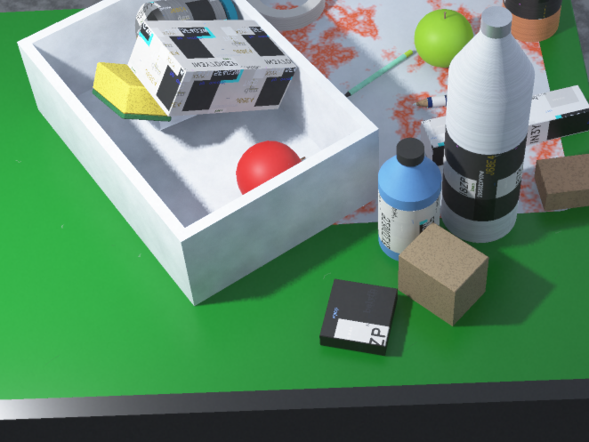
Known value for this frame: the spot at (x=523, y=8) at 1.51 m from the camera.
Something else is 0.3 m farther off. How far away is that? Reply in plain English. Going by the figure you gave, it's 1.81 m.
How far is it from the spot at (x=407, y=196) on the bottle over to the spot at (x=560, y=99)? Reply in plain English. Straight line: 0.28 m.
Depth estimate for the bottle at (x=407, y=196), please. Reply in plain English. It's 1.27 m away.
